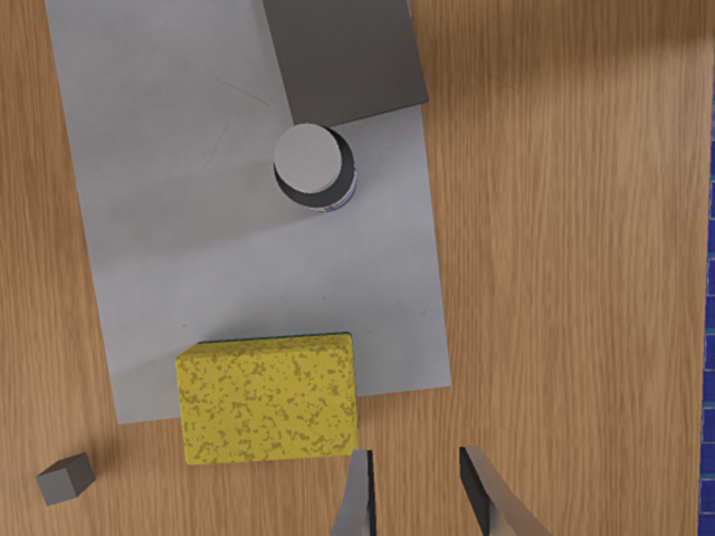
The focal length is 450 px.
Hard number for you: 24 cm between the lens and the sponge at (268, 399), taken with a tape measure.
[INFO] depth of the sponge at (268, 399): 24 cm
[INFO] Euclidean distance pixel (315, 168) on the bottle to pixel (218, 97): 12 cm
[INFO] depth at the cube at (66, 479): 26 cm
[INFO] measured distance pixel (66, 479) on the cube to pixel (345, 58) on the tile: 29 cm
